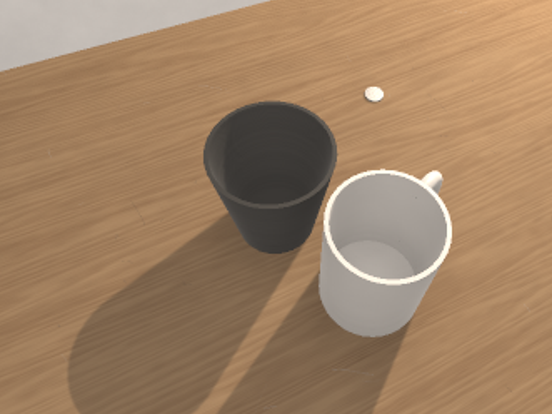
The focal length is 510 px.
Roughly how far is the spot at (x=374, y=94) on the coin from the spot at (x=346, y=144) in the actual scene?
~2.7 in
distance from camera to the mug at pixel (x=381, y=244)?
~16 in
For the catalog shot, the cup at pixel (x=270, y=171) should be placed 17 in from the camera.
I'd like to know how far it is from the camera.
~16.6 in
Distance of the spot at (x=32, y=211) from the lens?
~17.4 in
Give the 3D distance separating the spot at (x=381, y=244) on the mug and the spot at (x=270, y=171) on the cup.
~4.2 in
